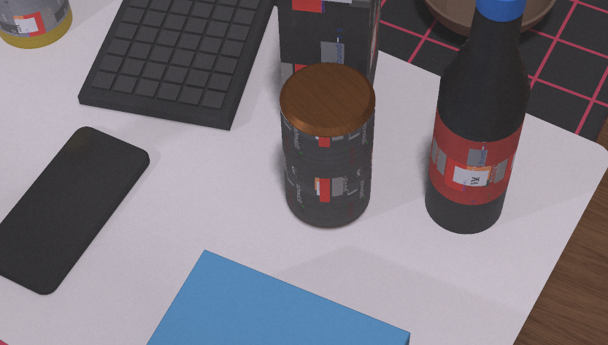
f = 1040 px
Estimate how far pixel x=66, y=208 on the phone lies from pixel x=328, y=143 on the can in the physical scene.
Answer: Approximately 8.9 inches
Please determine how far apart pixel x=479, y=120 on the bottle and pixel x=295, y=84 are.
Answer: Approximately 5.1 inches
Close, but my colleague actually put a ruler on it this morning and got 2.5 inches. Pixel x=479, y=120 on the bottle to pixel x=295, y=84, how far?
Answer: 2.5 inches
